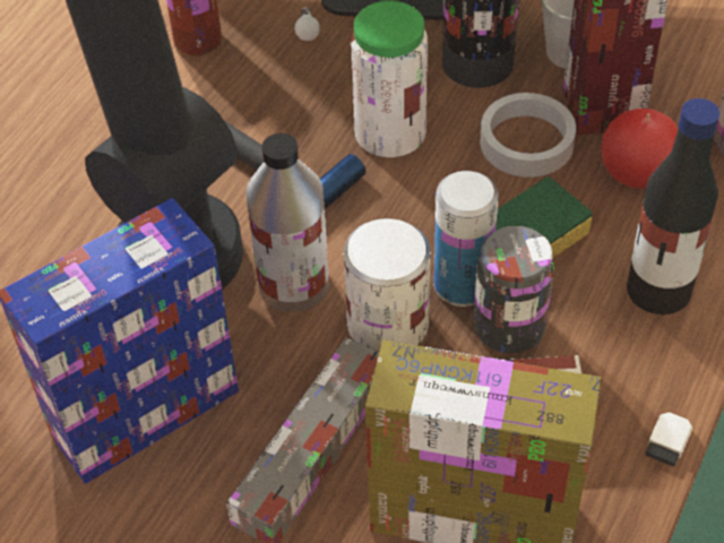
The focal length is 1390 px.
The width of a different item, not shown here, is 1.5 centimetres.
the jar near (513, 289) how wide About 6.4 centimetres
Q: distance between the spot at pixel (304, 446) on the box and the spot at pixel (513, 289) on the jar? About 21.9 centimetres
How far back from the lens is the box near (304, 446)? About 114.5 centimetres
